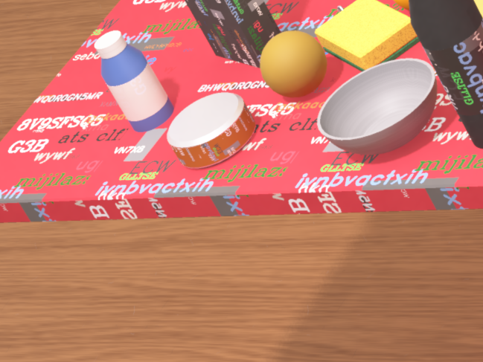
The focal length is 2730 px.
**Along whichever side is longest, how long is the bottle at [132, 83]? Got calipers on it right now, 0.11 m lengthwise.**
0.11 m

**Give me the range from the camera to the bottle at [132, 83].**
2.77 m

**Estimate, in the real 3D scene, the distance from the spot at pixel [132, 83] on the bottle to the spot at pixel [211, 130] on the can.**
0.14 m

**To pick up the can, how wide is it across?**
0.08 m

